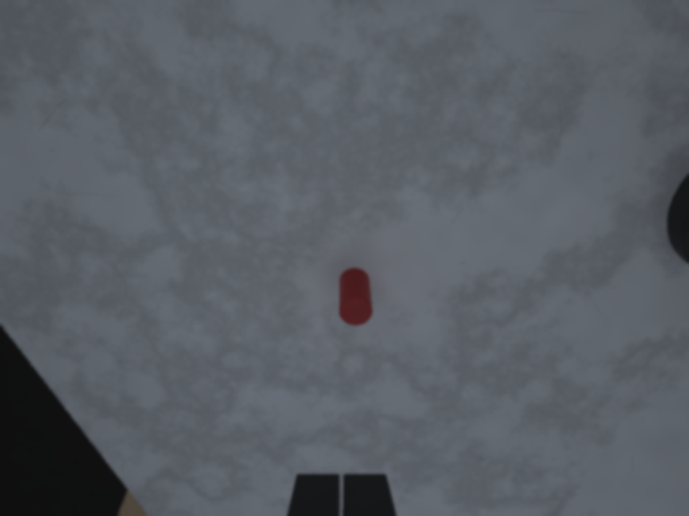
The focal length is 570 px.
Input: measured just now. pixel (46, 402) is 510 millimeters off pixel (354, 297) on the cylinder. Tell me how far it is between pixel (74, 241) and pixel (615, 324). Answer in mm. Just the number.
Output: 295
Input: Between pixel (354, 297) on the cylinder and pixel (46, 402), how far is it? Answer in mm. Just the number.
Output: 510
